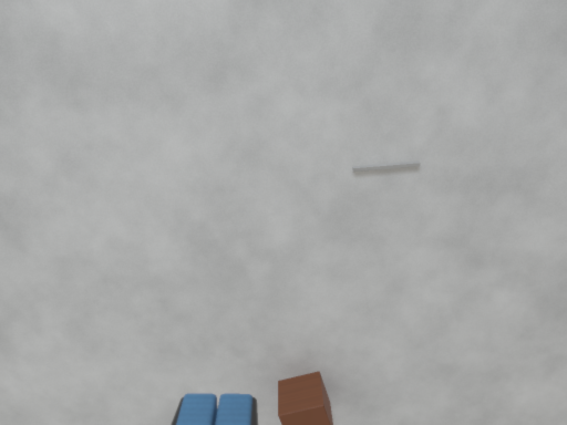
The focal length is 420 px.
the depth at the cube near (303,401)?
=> 33.3 cm
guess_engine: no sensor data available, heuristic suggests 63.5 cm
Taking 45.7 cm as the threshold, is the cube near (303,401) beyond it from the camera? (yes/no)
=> no
